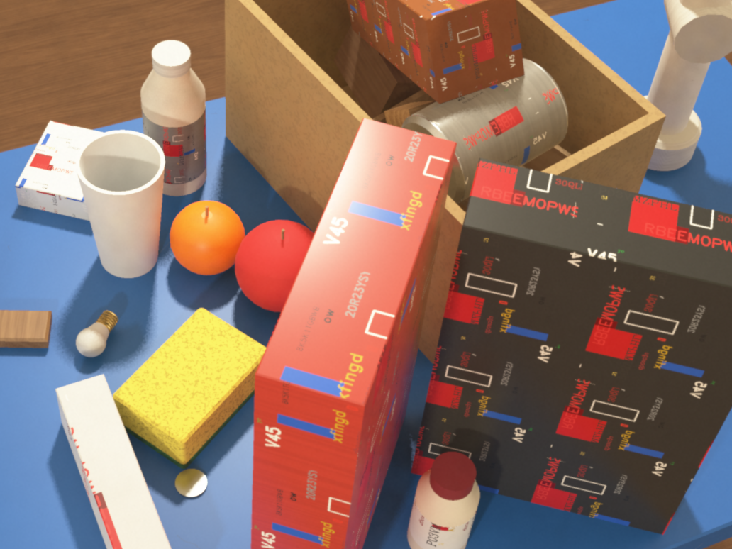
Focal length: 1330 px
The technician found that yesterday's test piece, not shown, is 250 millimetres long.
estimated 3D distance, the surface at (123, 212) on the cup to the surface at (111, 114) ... 1274 millimetres
